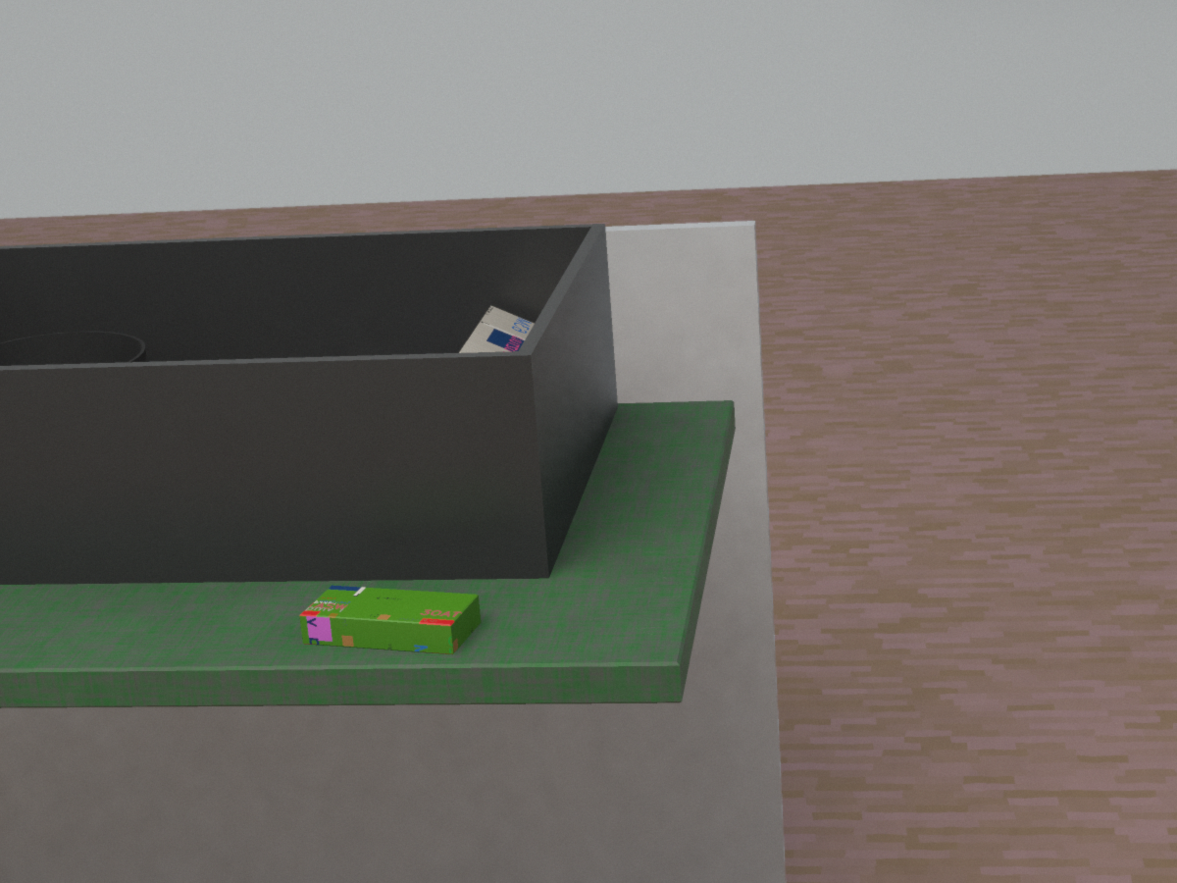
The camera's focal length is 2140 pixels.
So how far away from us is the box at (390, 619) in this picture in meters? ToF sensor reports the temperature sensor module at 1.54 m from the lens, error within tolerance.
approximately 1.45 m
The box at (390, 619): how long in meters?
approximately 0.12 m
